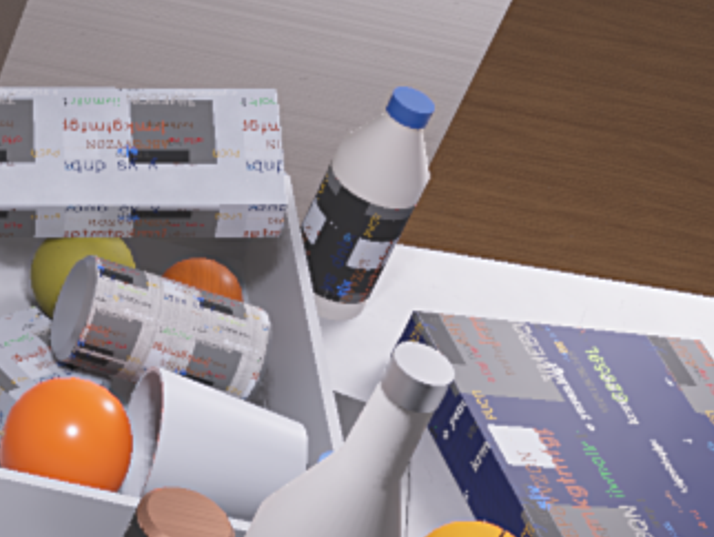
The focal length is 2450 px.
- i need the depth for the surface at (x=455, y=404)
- 5.3 feet
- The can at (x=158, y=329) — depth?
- 4.8 feet
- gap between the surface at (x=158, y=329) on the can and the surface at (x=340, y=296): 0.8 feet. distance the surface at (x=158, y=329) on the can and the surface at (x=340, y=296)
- 0.8 feet
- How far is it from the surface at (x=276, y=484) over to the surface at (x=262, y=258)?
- 0.9 feet
